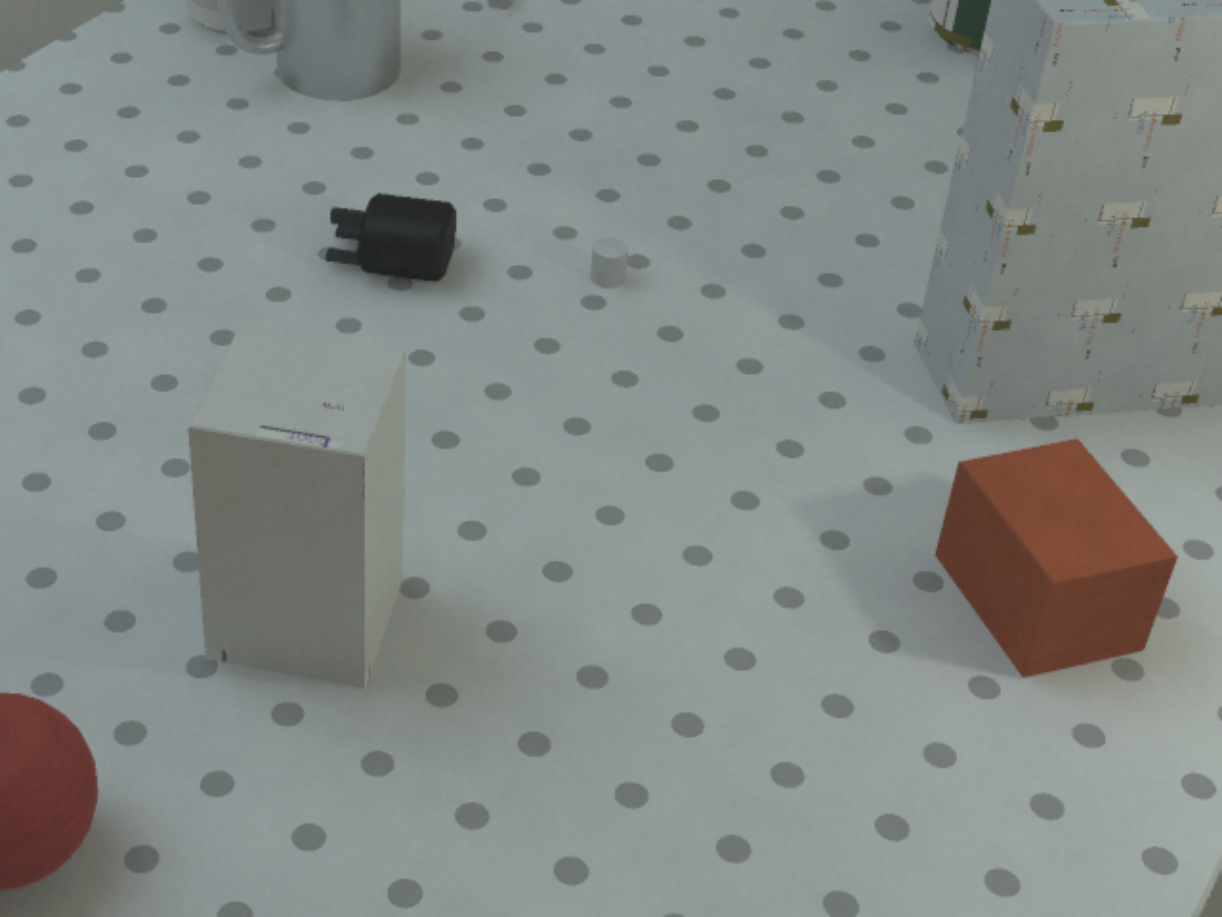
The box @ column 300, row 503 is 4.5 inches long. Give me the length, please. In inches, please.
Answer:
4.5 inches
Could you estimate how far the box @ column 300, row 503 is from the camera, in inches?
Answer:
24.5 inches
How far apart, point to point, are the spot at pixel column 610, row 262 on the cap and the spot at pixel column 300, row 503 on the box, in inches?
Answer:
10.3 inches
